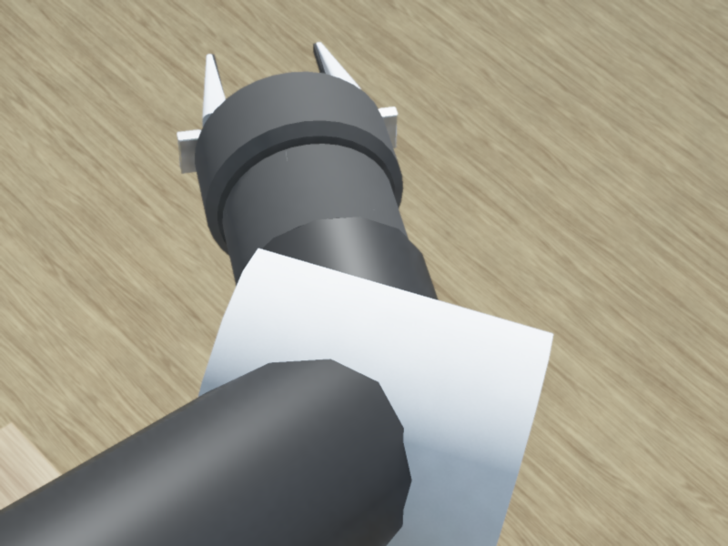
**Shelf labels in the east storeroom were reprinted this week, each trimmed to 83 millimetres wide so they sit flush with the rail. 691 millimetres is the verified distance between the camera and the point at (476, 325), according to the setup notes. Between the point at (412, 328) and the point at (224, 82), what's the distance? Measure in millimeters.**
2252 millimetres.

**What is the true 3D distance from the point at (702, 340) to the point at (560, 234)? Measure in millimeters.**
293 millimetres.

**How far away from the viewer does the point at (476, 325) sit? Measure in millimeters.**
691 millimetres.

